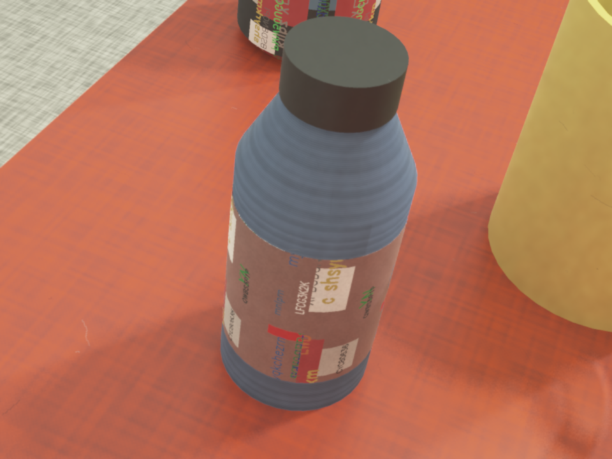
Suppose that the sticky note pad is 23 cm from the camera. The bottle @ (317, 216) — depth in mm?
213
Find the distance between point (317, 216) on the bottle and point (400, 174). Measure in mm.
24
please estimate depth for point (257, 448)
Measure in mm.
259
